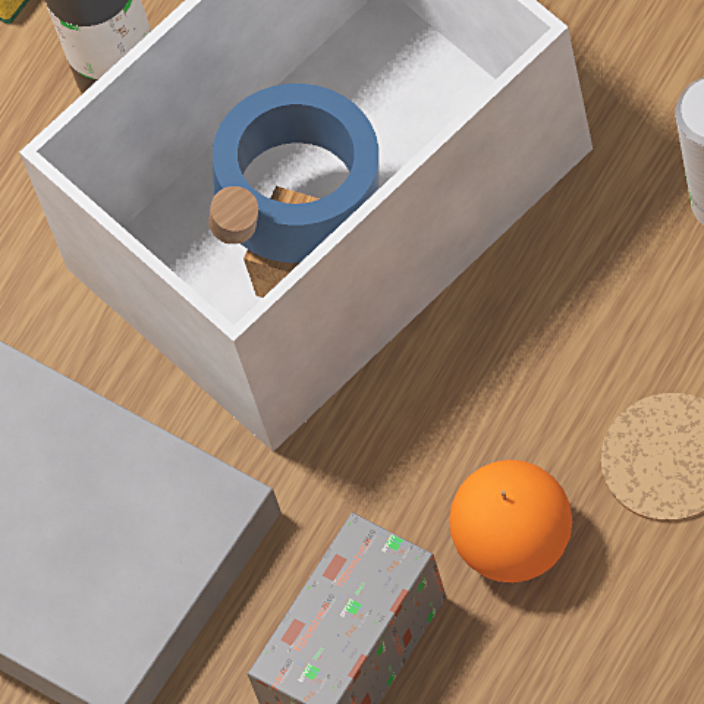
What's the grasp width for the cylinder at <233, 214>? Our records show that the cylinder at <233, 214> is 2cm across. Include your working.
Actual span: about 2.0 cm (from the question)
No estimate is needed, so the answer is 2.0 cm.
